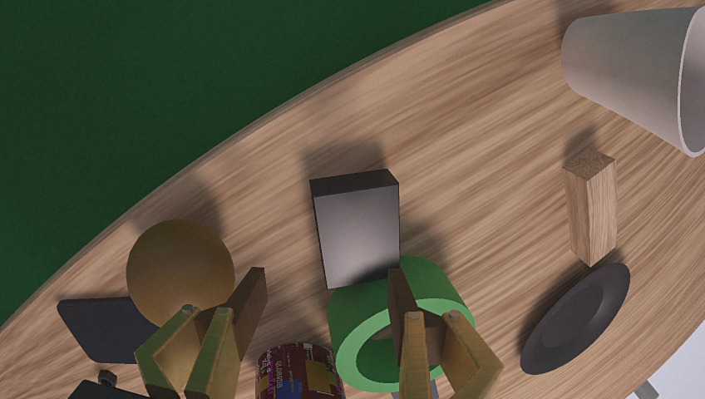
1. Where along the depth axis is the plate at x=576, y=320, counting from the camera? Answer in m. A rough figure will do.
About 0.34 meters.
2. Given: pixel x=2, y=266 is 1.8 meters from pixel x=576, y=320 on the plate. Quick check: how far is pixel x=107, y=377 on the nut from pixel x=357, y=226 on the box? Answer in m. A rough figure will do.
It comes to 0.29 meters.
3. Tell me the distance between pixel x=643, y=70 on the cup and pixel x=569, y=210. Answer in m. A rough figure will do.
0.16 meters
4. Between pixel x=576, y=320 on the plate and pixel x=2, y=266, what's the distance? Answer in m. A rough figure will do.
I get 1.8 meters.
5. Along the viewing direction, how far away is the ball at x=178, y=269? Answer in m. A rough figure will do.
0.15 meters from the camera.
